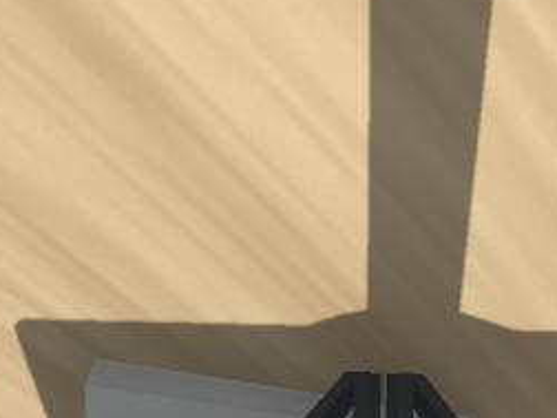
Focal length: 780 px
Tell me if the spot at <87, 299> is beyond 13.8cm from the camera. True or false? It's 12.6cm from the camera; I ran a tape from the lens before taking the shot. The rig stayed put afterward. false
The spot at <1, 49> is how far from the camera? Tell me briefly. The depth is 10.2cm.
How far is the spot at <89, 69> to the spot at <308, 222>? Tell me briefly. Straight line: 3.5cm.
